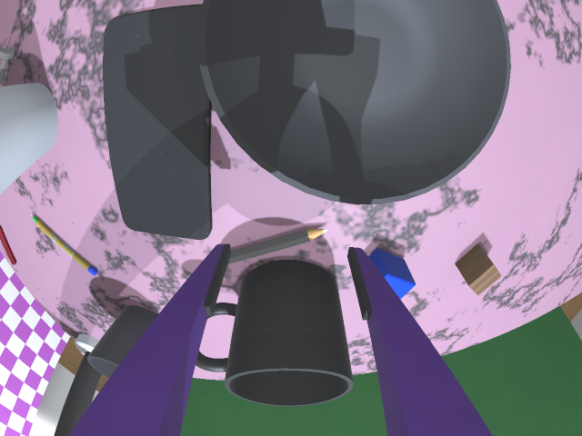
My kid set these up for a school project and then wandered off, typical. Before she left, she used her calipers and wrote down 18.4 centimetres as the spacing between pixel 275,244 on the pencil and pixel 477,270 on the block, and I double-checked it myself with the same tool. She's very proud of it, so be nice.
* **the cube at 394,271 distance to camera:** 17.8 centimetres
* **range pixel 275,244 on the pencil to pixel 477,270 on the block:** 18.4 centimetres
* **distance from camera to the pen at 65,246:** 19.4 centimetres
